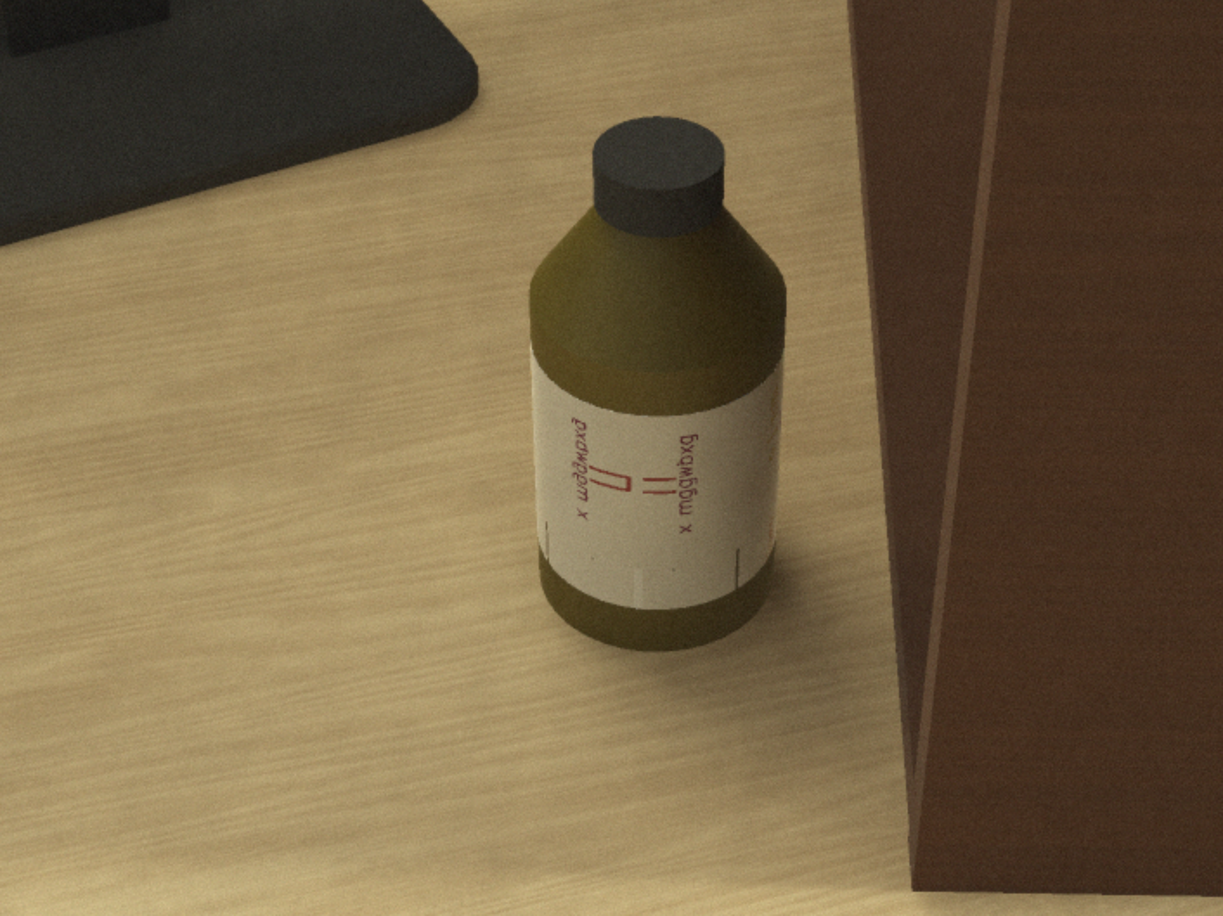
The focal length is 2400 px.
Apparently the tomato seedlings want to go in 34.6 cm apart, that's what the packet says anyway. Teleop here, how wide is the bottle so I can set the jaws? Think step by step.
Depth ≈ 56.8 cm
Opposite edges: (532, 384), (782, 384)
Size in pixels = 782 − 532 = 250 px
Real size = depth × size in pixels / focal length = 56.8 × 250 / 2400 = 5.9 cm
